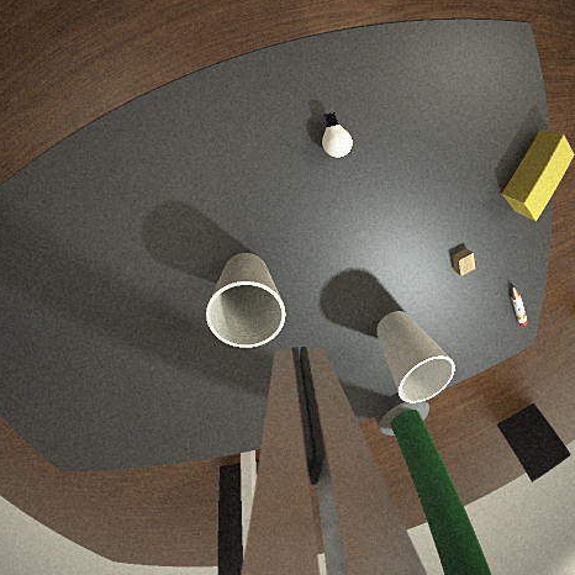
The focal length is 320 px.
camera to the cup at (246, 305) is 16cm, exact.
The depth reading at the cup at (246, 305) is 16cm.
